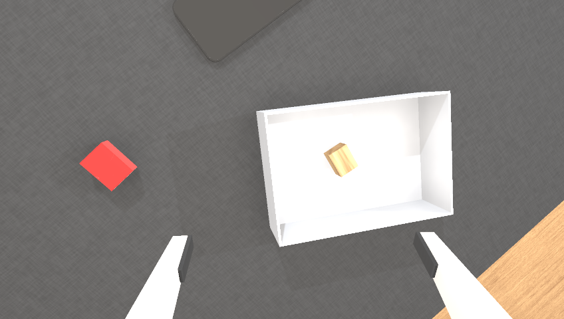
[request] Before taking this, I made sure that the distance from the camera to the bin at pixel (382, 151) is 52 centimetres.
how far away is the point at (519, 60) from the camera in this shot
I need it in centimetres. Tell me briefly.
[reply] 55 centimetres.
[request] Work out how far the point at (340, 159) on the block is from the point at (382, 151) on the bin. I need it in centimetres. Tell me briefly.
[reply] I get 8 centimetres.
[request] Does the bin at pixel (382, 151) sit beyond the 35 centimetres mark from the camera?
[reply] Yes
